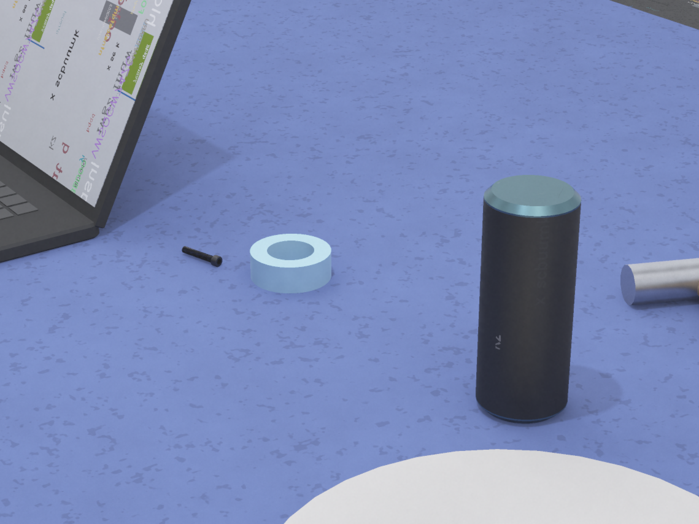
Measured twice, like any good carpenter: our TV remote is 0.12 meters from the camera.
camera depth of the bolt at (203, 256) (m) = 1.1
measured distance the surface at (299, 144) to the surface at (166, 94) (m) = 0.17
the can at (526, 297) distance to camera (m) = 0.87
